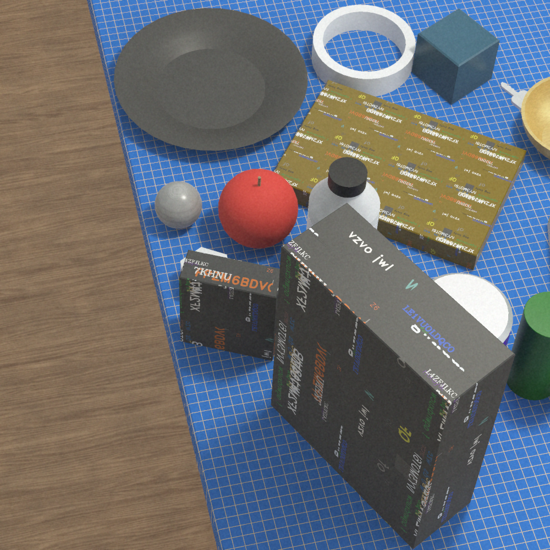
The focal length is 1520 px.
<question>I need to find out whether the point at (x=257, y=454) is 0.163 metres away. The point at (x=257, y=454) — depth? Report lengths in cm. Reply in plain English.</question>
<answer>115.9 cm, roughly.</answer>
